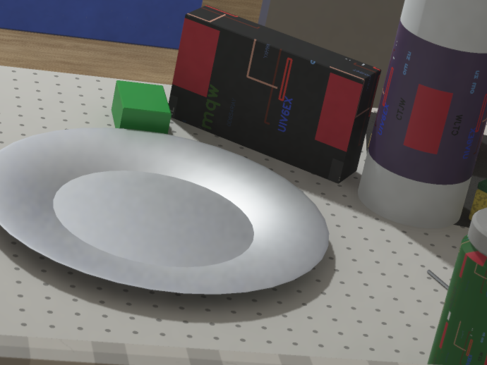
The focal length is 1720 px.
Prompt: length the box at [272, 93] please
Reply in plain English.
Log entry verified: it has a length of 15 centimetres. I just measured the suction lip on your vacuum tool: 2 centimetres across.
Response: The stated value is 15 centimetres.

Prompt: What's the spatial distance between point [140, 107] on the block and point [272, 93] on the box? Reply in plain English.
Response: Straight line: 10 centimetres.

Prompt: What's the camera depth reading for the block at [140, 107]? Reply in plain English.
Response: Depth: 123 centimetres.

